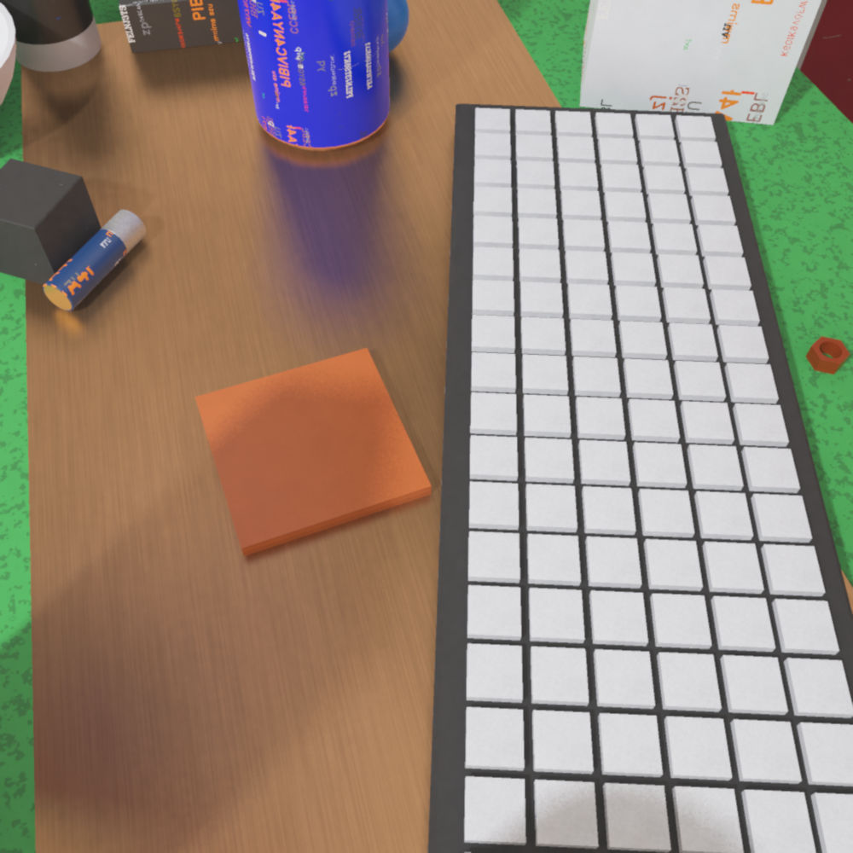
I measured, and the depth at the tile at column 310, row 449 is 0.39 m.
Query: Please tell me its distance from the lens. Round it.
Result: 0.39 m
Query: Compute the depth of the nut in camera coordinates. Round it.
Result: roughly 0.43 m
